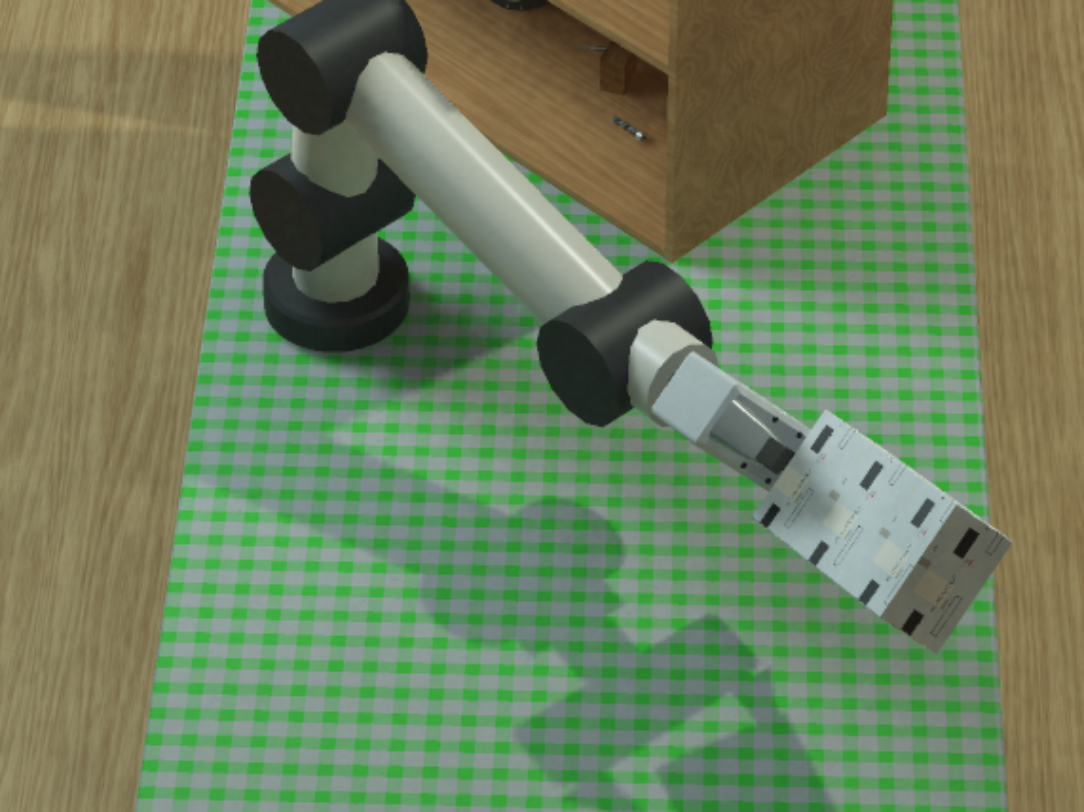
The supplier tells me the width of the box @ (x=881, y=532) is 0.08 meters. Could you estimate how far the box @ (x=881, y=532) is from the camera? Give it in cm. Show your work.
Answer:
Real span ≈ 8.0 cm, as given
Edges: (841, 587), (921, 476)
Apparent span = √((921 - 841)² + (587 - 476)²) = 137 px
Focal length ≈ 4470 px
Depth = focal length × real span / apparent span = 4470 × 8.0 / 137 = 261.0 cm
